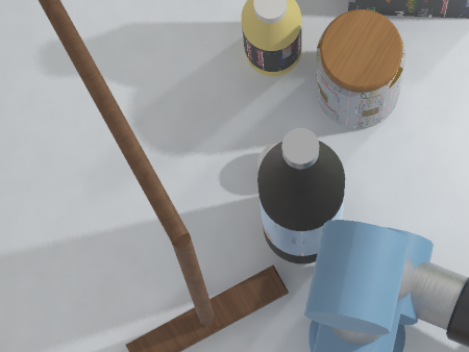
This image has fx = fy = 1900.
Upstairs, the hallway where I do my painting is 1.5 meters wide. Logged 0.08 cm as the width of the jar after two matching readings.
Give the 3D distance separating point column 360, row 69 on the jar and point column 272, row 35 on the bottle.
Approx. 0.09 meters.

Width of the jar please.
I think there's been a mix-up: it looks like 0.08 meters, not 0.08 cm.

